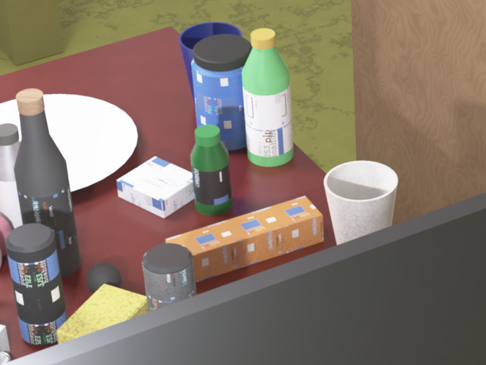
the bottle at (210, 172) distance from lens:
2.09 metres
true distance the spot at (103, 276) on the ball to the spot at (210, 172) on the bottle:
0.2 metres
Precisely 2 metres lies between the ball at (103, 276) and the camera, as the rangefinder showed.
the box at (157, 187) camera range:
2.17 metres
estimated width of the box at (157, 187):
0.09 metres
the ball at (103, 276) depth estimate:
2 metres
